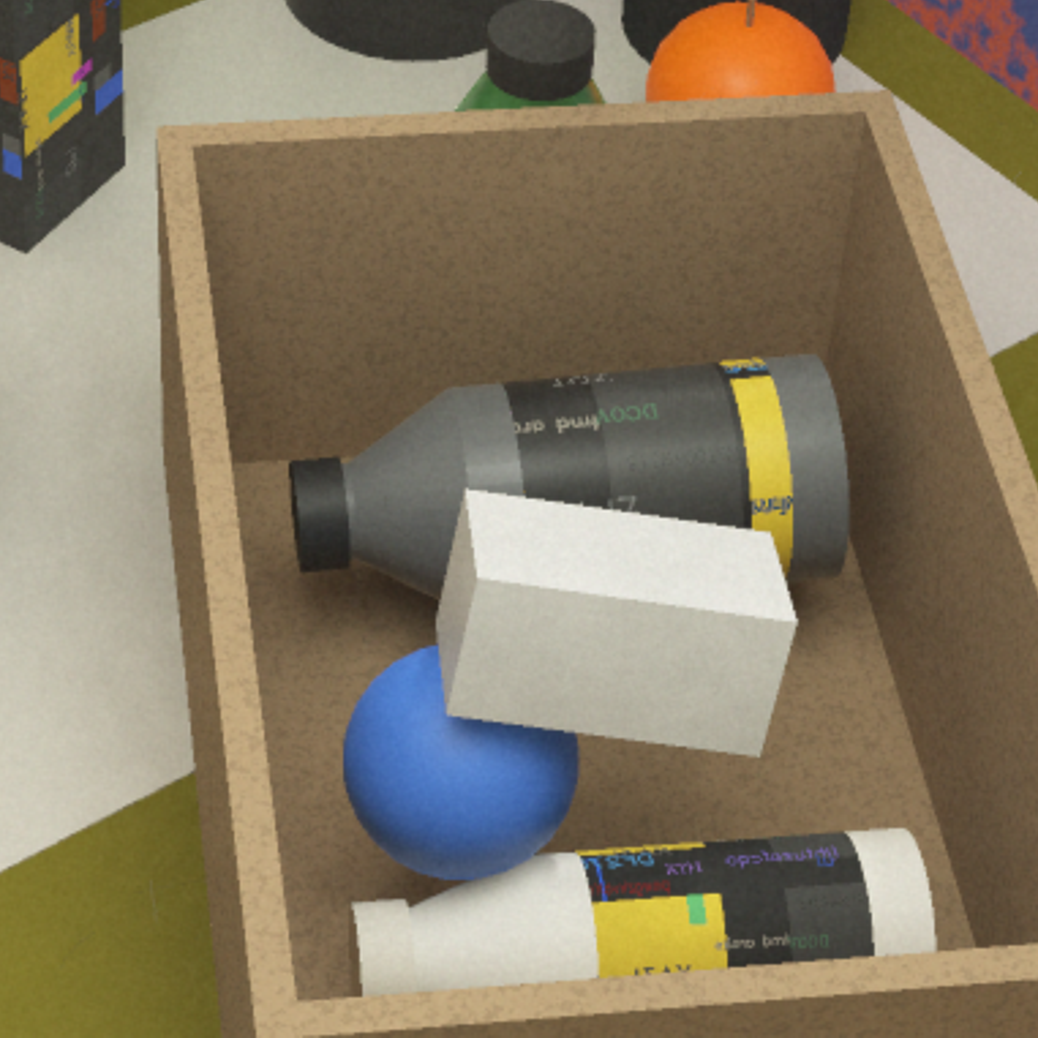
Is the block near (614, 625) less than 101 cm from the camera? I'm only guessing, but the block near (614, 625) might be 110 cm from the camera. yes
